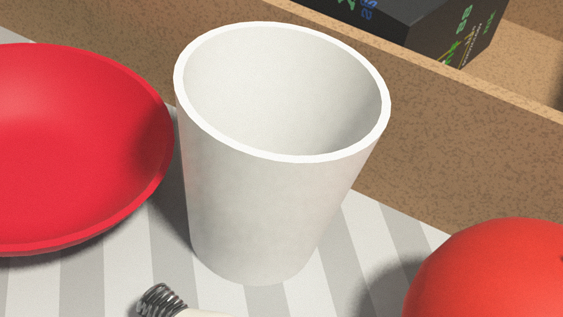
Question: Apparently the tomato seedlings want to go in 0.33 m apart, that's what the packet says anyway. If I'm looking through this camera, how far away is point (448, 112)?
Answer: 0.272 m

